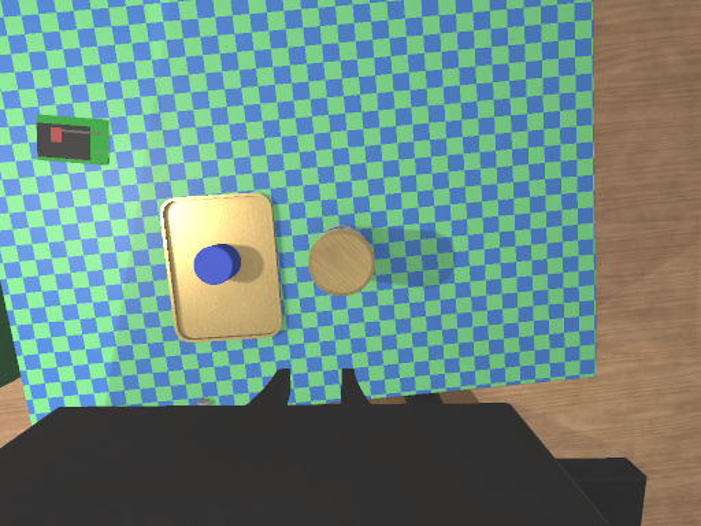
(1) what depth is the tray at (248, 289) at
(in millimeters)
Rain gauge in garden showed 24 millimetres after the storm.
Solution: 500 millimetres
